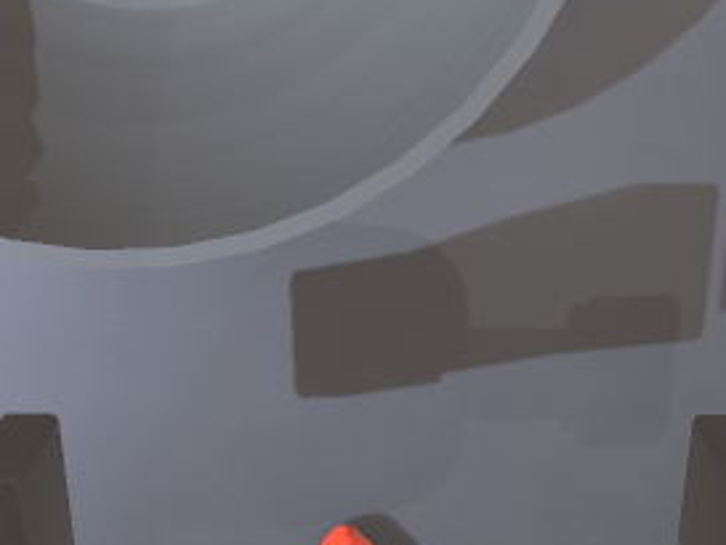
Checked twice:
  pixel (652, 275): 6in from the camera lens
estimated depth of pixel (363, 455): 6.4in
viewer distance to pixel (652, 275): 6in
